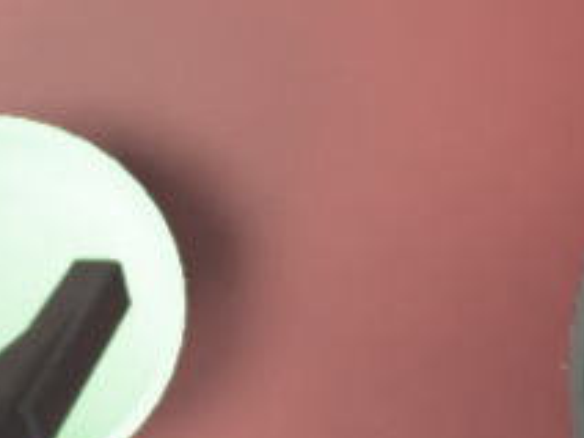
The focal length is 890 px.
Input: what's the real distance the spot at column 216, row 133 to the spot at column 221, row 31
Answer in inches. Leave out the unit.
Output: 1
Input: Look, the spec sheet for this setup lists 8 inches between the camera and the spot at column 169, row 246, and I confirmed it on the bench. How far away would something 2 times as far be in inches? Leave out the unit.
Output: 16
